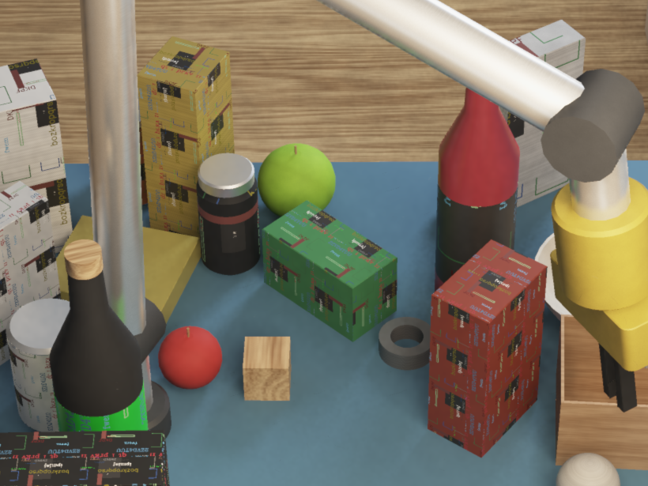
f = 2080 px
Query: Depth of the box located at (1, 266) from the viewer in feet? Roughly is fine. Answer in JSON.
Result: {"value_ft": 6}
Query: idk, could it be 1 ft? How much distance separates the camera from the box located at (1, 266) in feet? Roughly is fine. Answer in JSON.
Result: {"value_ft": 6}
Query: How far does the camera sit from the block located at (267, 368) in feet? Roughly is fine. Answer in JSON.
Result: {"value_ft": 6}
